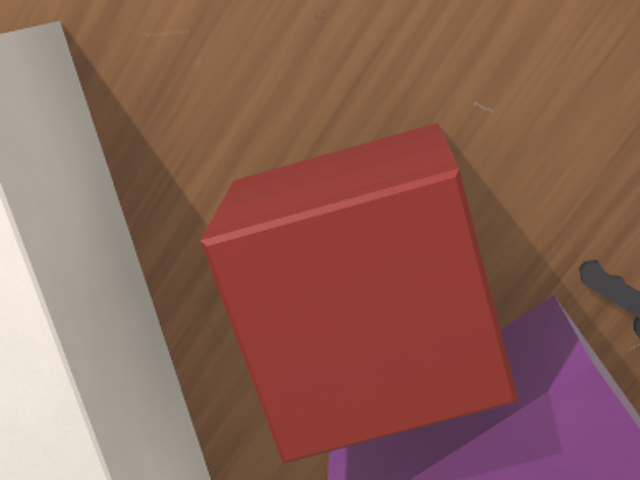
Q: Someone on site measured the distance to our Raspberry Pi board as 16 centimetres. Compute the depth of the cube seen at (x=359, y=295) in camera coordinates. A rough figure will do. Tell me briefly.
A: It's roughly 21 centimetres from the lens.
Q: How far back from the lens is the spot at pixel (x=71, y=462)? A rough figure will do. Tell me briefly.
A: That's 21 centimetres.
